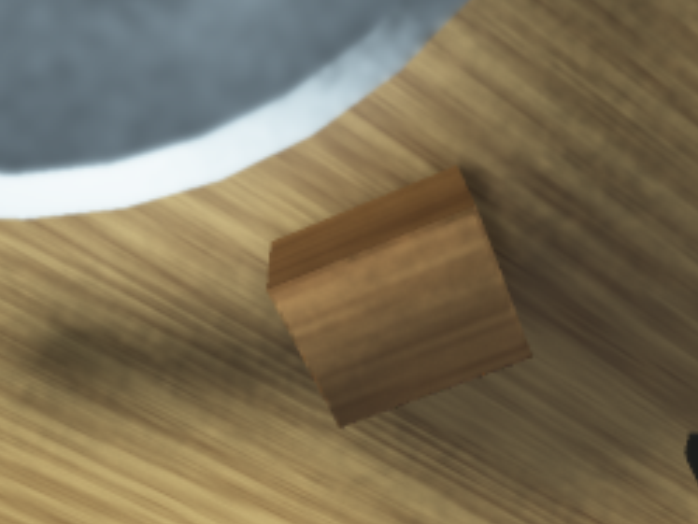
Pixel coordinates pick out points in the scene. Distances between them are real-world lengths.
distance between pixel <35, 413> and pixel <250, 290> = 5cm.
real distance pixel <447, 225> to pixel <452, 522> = 8cm.
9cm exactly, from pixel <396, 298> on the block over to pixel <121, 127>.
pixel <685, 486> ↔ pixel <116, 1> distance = 16cm.
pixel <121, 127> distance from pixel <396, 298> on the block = 9cm.
